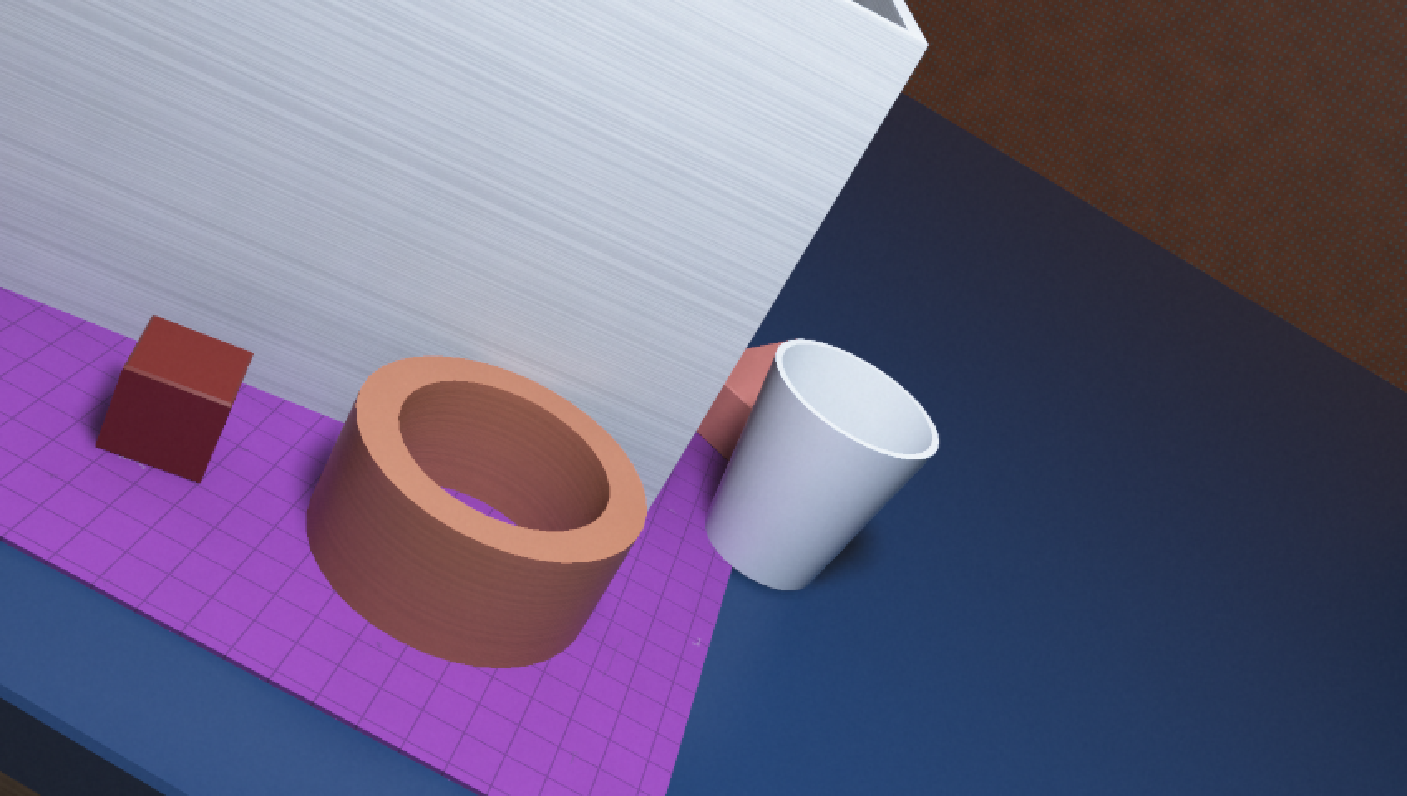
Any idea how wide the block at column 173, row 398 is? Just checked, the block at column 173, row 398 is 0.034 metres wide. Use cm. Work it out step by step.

Real size: about 3.4 cm (given)
There's nothing to calculate: the width is 3.4 cm.
